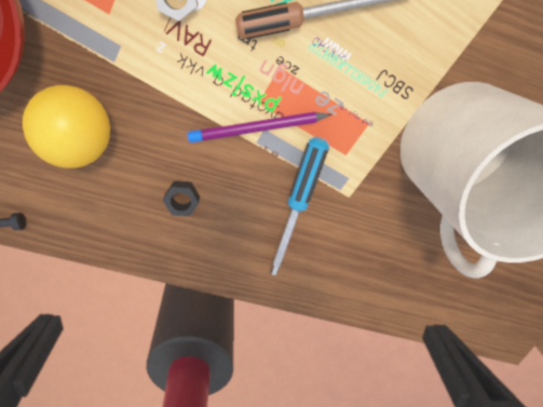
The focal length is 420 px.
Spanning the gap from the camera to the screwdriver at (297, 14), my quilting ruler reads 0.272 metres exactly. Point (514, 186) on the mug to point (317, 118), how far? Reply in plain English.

0.151 metres

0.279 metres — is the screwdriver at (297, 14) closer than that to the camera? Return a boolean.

true

